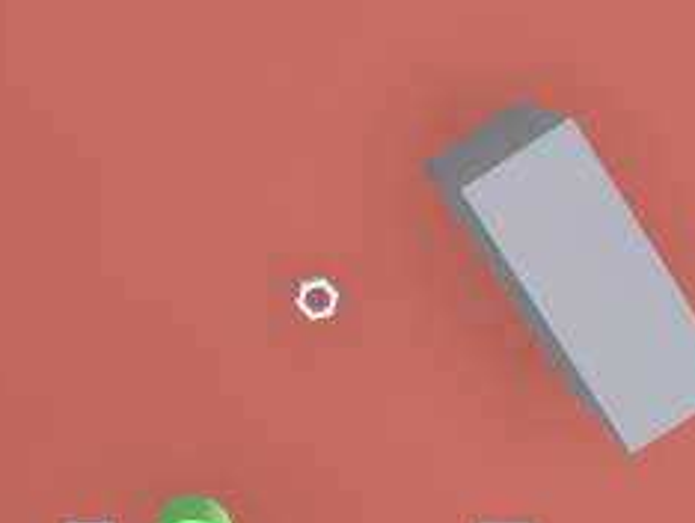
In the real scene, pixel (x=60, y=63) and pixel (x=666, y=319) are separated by 8 in, point to point.
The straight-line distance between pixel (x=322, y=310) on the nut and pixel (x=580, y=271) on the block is 4 in.
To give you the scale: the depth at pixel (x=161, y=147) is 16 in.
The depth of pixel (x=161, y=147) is 16 in.
